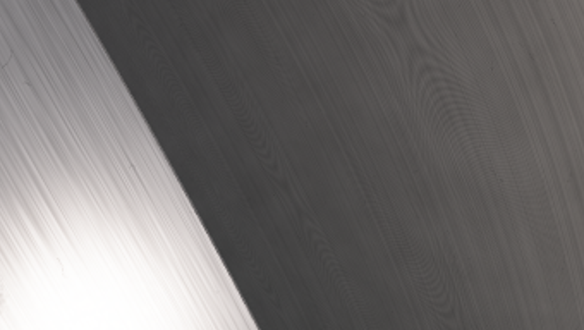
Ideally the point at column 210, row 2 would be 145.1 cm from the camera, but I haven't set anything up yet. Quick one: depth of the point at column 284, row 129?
The depth of the point at column 284, row 129 is 63 cm.
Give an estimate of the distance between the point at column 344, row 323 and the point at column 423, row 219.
The distance from the point at column 344, row 323 to the point at column 423, row 219 is 24.5 cm.
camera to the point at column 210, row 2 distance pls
In camera coordinates, the point at column 210, row 2 has a depth of 60.8 cm.
